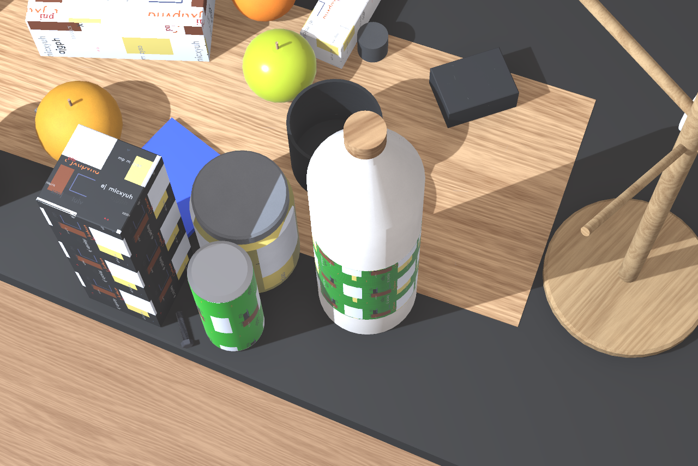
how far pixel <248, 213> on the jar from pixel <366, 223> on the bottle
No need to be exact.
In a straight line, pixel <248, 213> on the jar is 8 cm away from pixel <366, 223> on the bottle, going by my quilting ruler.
It comes to 8 cm.

